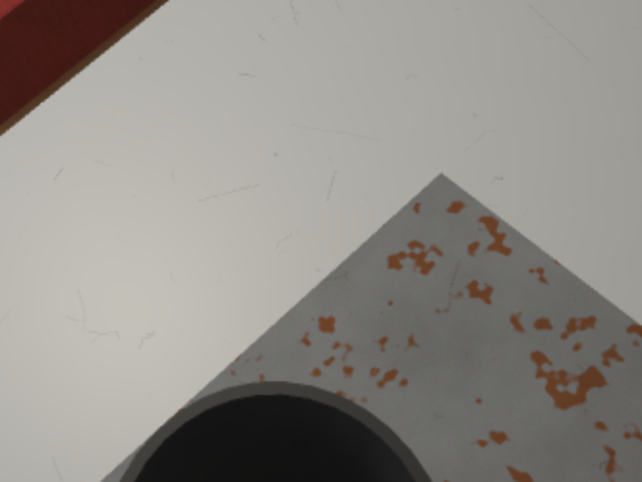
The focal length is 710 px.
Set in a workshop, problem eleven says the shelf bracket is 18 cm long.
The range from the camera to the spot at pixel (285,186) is 31.1 cm.
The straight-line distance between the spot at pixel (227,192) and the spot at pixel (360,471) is 15.5 cm.
